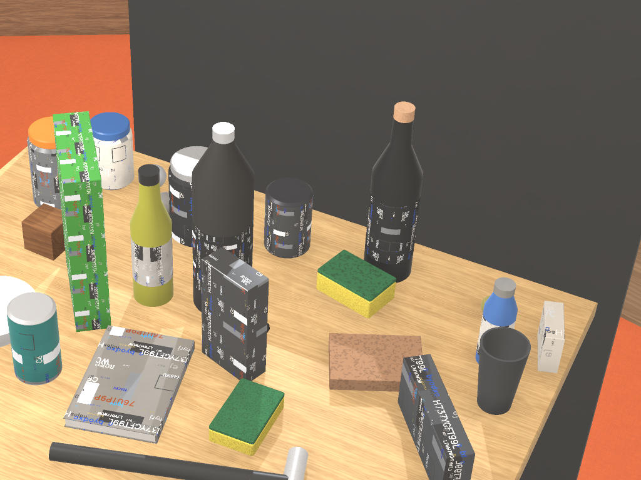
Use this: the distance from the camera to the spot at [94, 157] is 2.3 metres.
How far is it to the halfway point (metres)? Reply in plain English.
It works out to 1.15 metres.
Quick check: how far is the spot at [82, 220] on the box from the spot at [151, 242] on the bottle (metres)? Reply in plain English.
Straight line: 0.17 metres.
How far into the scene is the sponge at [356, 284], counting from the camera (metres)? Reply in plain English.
Depth: 2.53 metres.
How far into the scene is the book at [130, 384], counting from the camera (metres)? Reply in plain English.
2.33 metres.
